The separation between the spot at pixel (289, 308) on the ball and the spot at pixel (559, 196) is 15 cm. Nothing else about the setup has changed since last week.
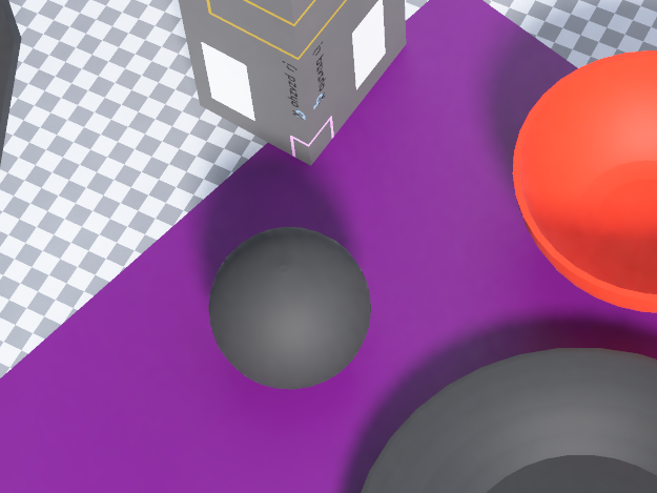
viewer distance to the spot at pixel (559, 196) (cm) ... 81
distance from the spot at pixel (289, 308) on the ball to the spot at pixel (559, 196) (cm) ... 15
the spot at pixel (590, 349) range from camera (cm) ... 76
